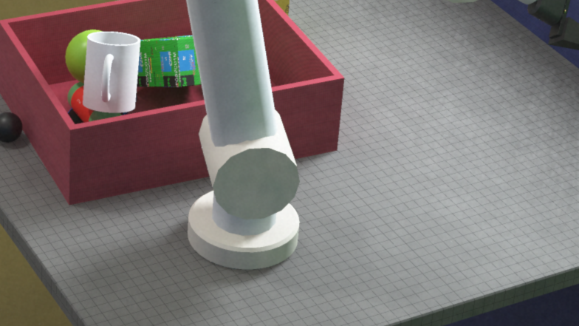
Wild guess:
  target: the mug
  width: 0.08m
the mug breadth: 0.07m.
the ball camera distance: 2.65m.
